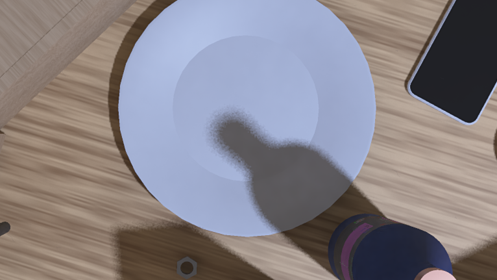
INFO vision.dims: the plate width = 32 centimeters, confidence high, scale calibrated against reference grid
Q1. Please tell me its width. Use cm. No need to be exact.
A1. 32

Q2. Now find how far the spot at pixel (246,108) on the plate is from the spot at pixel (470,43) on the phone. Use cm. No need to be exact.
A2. 29

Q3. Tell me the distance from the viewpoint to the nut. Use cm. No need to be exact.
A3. 145

